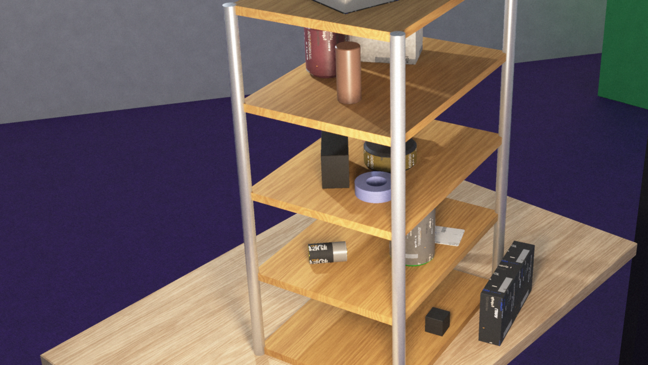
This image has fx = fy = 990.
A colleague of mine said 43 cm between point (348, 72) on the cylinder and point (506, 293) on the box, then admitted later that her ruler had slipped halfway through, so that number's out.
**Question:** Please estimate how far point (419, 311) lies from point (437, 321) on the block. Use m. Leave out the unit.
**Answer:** 0.08

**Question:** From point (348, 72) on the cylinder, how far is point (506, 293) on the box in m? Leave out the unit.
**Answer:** 0.48

